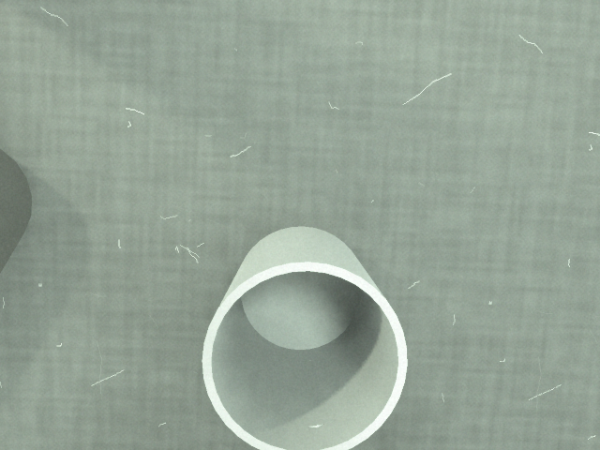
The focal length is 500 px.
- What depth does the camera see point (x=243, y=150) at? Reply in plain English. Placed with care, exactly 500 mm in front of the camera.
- The depth is 500 mm.
